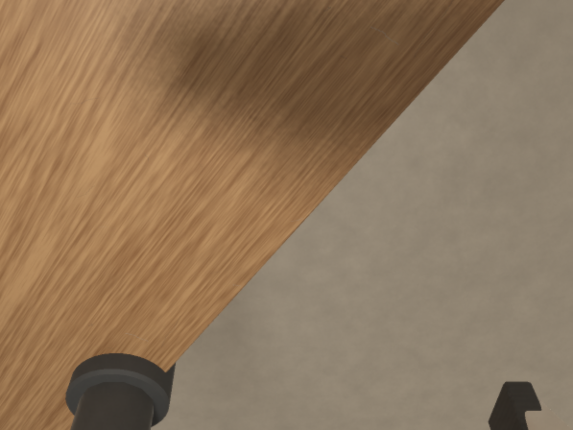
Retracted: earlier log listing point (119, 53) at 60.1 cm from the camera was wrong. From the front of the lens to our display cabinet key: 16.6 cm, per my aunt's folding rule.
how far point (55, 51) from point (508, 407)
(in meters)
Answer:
Roughly 0.312 m in a straight line.
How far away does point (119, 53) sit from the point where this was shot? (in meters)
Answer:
0.324 m from the camera.
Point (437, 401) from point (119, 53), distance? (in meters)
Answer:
Straight line: 1.9 m.
